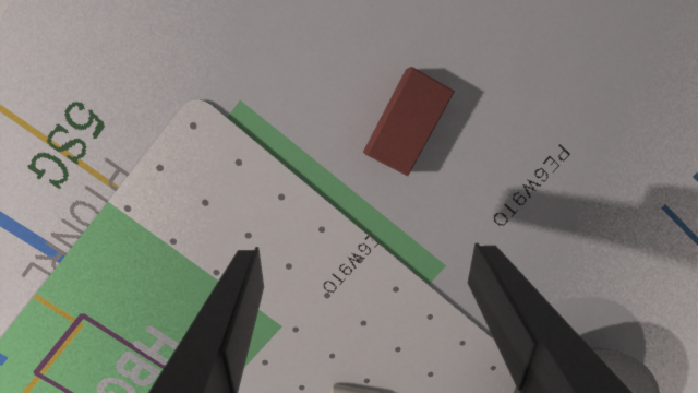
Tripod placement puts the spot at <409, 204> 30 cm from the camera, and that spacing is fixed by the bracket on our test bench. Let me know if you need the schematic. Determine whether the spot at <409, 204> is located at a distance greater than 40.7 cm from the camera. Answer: nope
